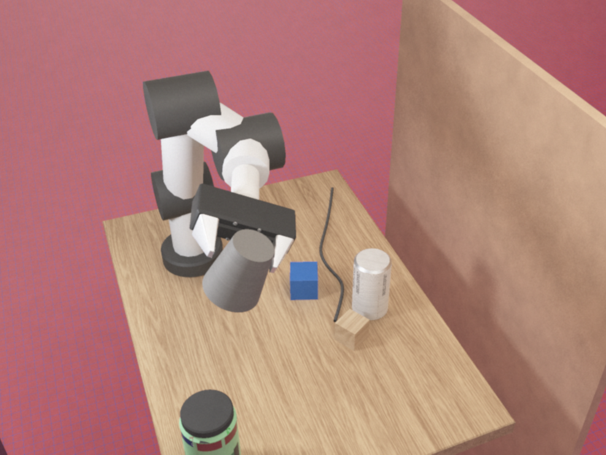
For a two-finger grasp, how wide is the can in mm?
about 64 mm
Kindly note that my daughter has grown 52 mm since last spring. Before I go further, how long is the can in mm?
about 129 mm
